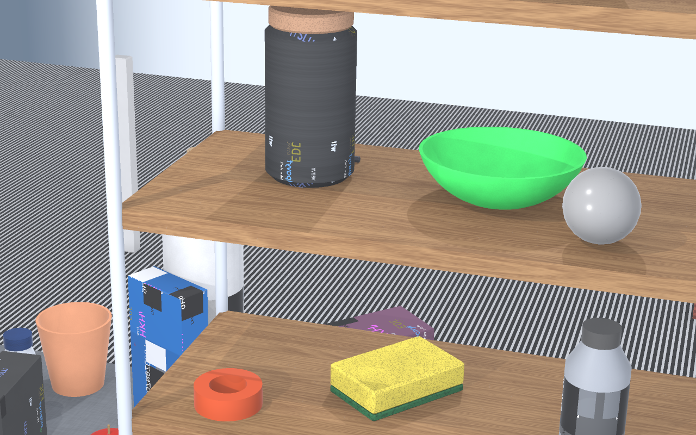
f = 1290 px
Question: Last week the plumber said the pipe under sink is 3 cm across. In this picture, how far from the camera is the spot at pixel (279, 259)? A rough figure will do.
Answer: about 415 cm

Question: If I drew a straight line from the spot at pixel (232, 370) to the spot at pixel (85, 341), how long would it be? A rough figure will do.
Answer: about 42 cm

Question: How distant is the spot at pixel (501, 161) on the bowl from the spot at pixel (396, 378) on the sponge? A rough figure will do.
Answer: about 20 cm

